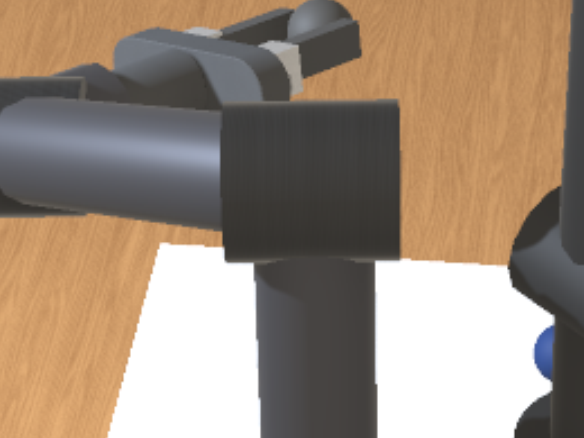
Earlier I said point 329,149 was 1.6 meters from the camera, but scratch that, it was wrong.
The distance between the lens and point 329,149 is 1.3 meters.
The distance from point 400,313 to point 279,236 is 0.64 meters.
